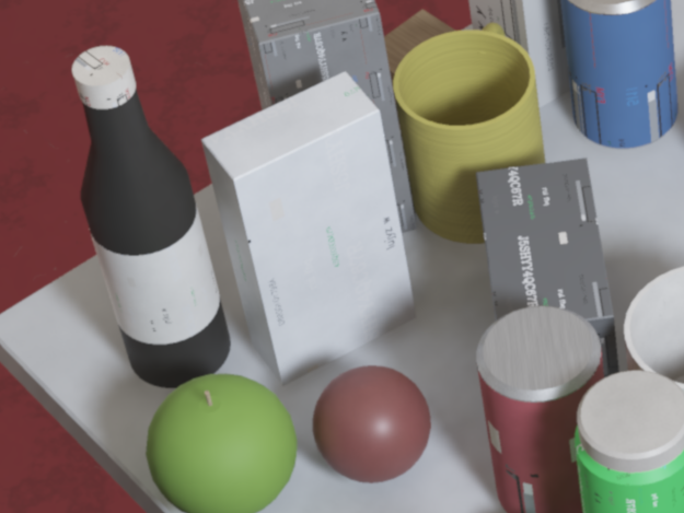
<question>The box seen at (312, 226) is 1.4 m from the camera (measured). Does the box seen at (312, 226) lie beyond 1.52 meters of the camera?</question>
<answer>no</answer>
